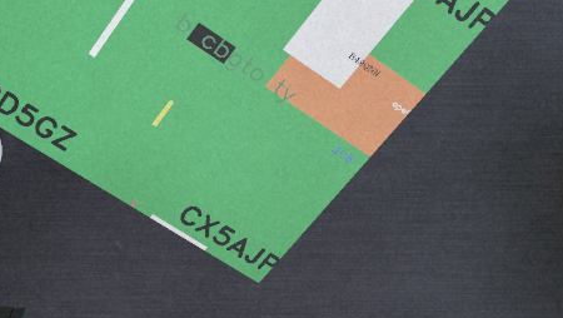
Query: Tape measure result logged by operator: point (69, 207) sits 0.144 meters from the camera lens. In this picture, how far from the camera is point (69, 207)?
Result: 0.144 meters.
